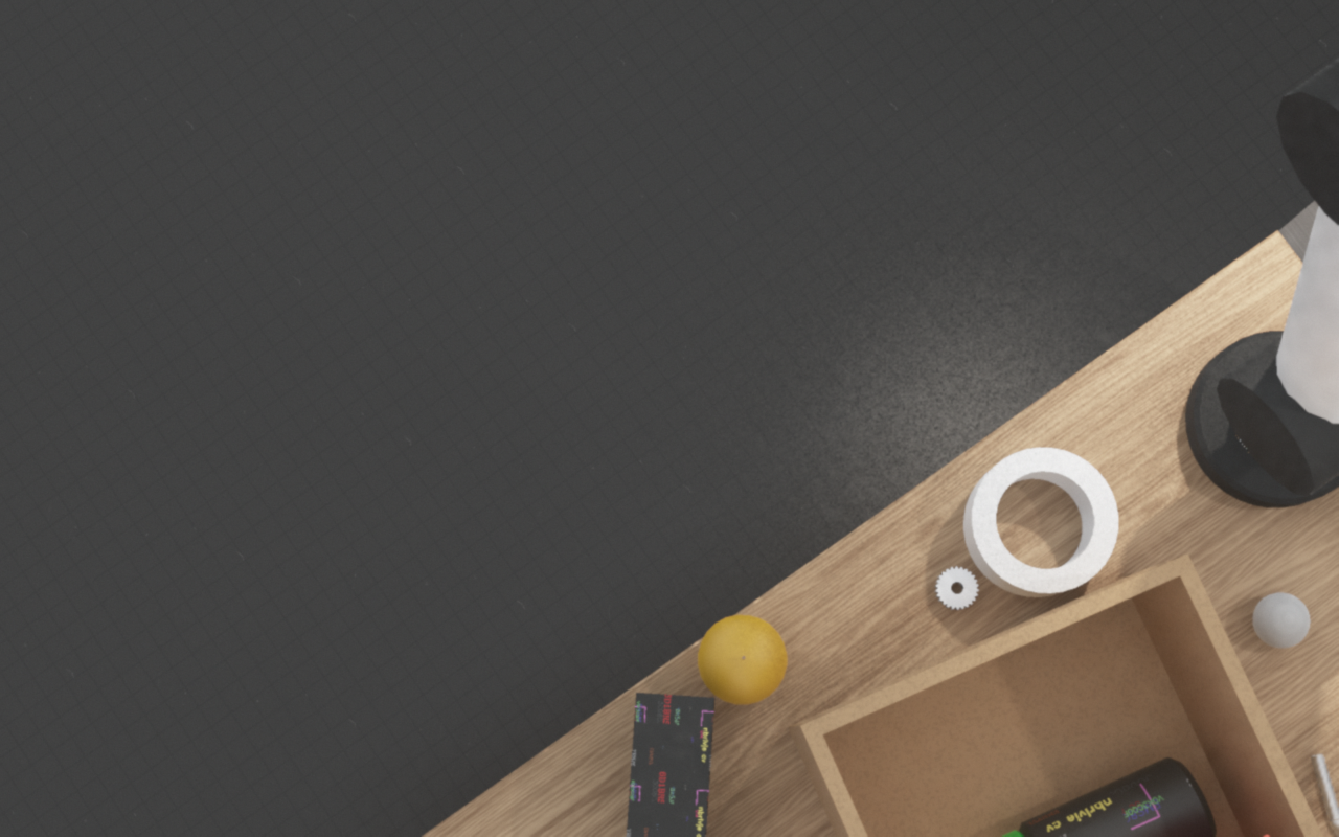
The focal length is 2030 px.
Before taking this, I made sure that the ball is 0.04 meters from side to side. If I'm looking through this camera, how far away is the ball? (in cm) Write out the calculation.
Physical size = 4.0 cm (from the question)
Endpoints: (1252, 620), (1309, 620)
Size in pixels = 1309 − 1252 = 57 px
Distance = focal length × physical size ÷ size in pixels = 2030 × 4.0 ÷ 57 = 142.5 cm
